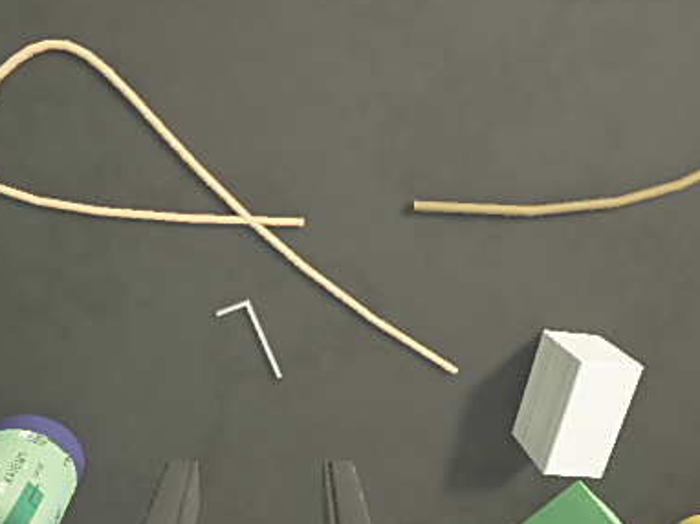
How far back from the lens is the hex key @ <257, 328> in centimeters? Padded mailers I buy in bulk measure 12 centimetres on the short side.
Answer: 29.6
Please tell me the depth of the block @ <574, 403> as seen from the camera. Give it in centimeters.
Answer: 30.3
